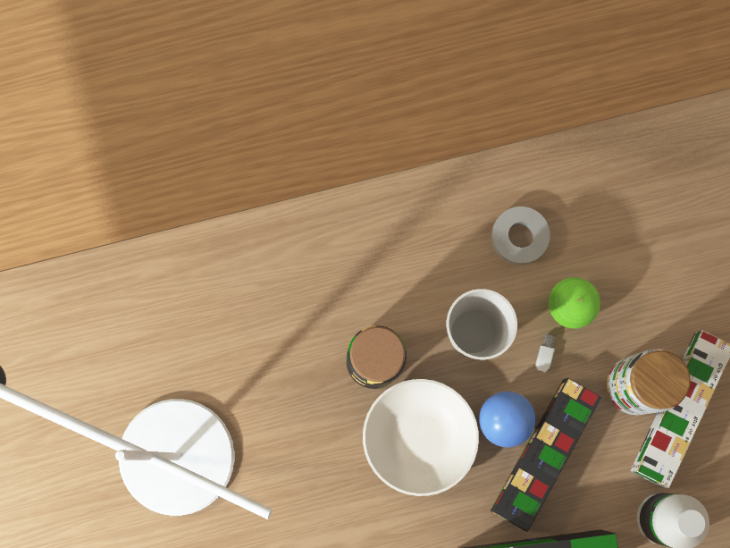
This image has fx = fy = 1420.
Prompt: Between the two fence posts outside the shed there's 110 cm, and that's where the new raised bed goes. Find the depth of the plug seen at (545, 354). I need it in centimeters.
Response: Approx. 174 cm

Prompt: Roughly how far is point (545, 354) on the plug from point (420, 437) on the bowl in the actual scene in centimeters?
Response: Approx. 18 cm

